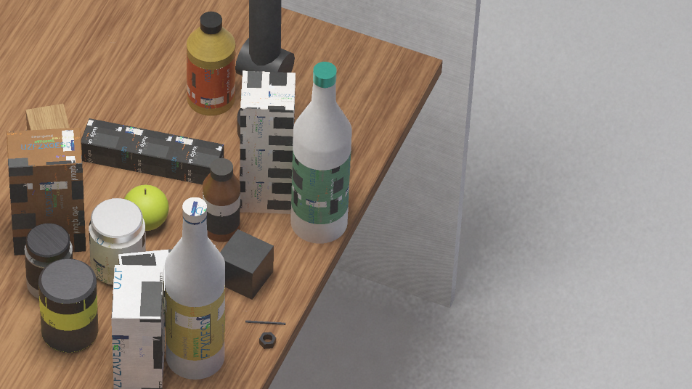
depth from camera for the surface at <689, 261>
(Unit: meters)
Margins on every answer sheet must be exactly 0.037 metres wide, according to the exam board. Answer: 5.47 m
